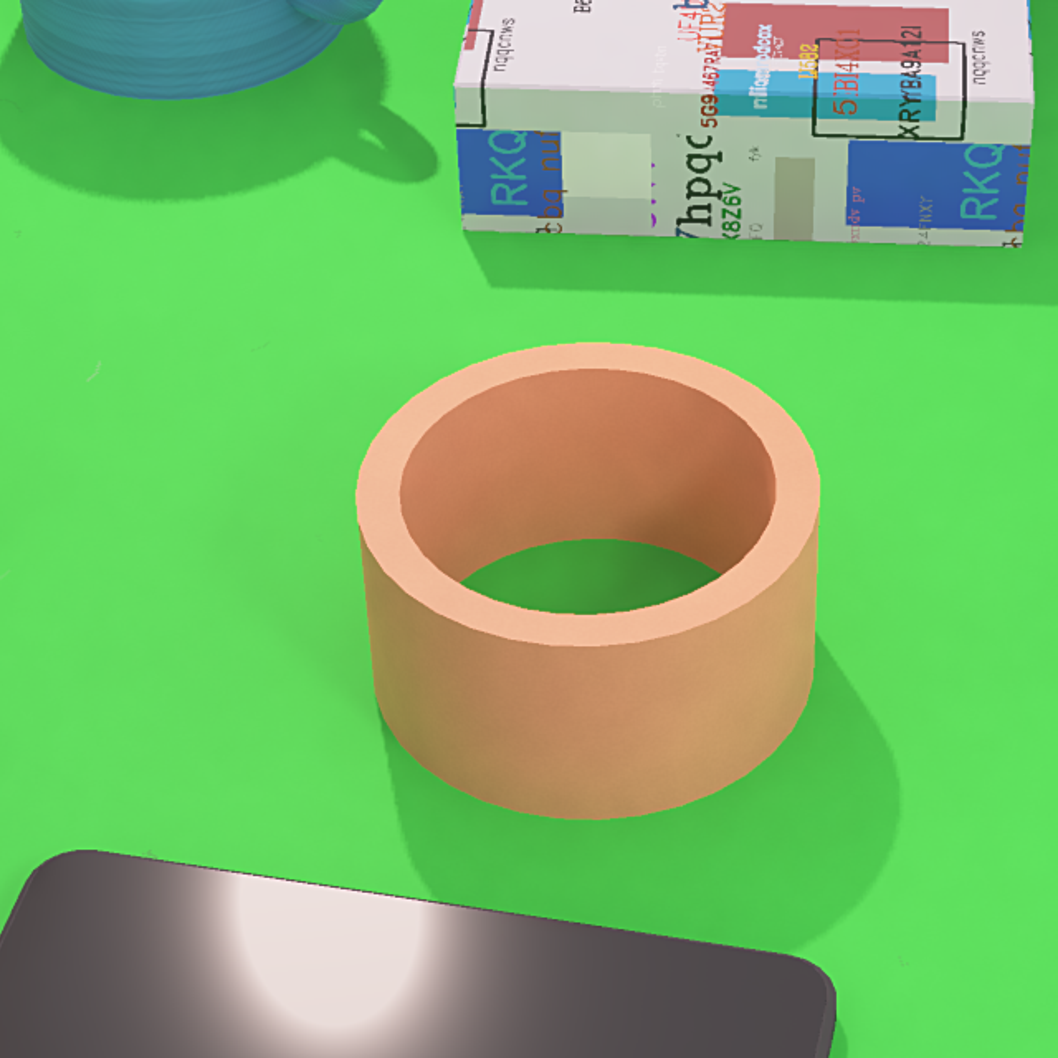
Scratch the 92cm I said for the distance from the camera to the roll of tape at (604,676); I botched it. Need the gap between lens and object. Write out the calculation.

True span ≈ 9.0 cm
Edges: (364, 581), (815, 581)
Span in pixels = 815 - 364 = 451 px
Focal length ≈ 3100 px
Depth = focal length * true span / span in pixels = 3100 * 9.0 / 451 = 61.9 cm
